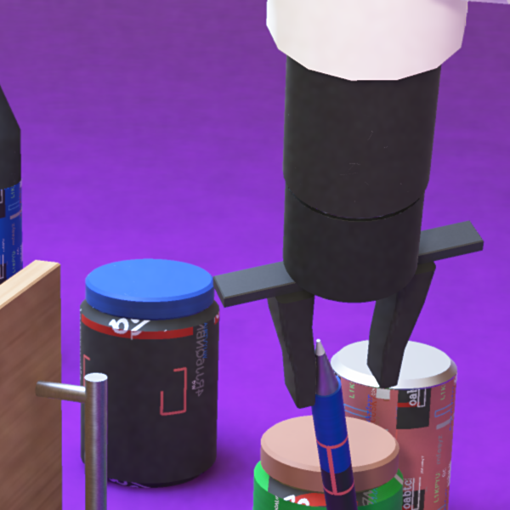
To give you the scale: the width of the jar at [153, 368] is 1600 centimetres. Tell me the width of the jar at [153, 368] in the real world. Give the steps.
1600 centimetres can't be right, so I'll go by the picture.
Depth ≈ 110.0 cm
Endpoints: (80, 373), (218, 373)
Size in the image = 218 − 80 = 138 px
Focal length ≈ 1730 px
Real size = depth × size in the image / focal length = 110.0 × 138 / 1730 = 8.8 cm
